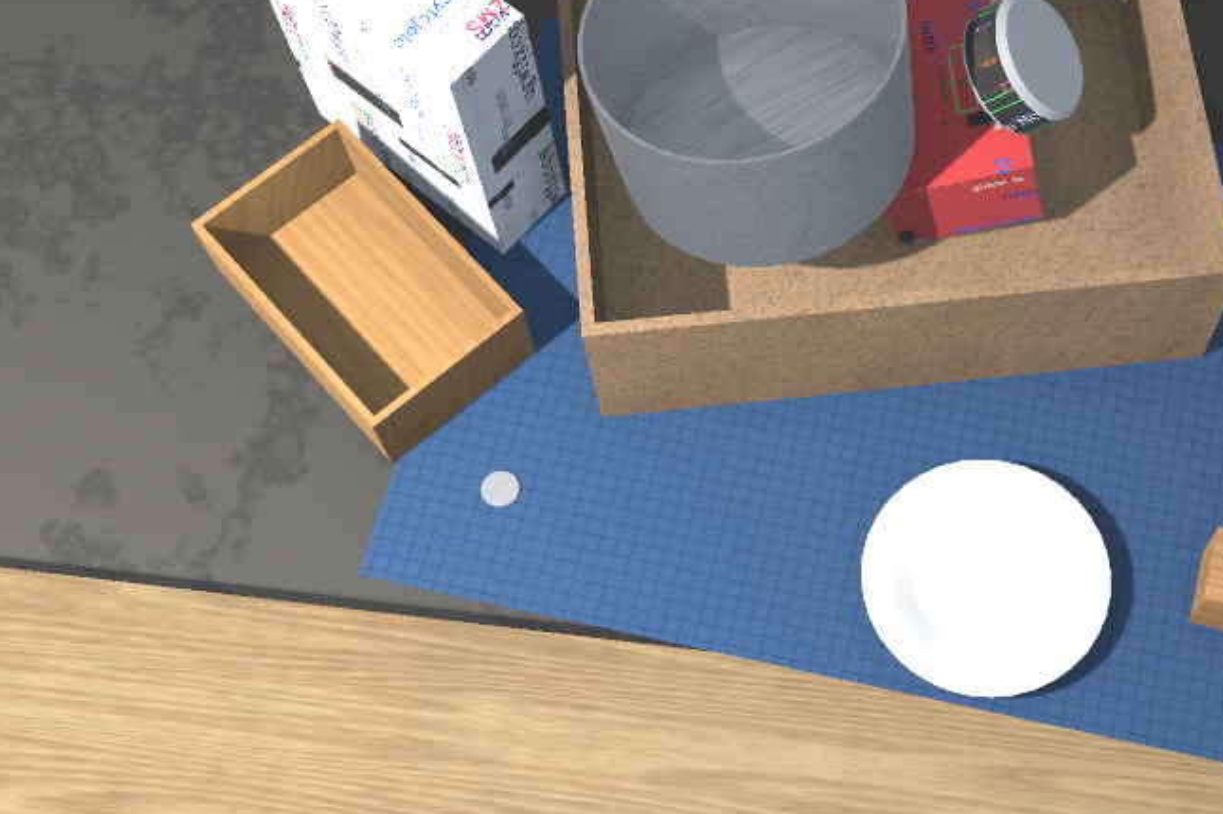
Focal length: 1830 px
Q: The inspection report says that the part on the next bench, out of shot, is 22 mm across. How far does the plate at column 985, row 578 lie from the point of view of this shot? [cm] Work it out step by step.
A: Real size ≈ 15.5 cm
Endpoints: (862, 578), (1110, 578)
Size in the image = 1110 − 862 = 248 px
Distance from the camera = focal length × real size ÷ size in the image = 1830 × 15.5 ÷ 248 = 114.4 cm
